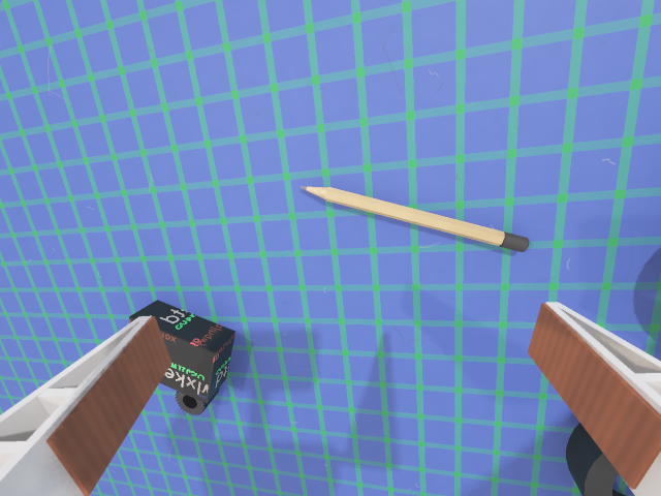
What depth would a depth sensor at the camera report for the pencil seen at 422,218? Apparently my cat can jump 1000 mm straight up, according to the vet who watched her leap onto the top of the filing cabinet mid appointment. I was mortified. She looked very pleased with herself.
184 mm

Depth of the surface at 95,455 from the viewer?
66 mm

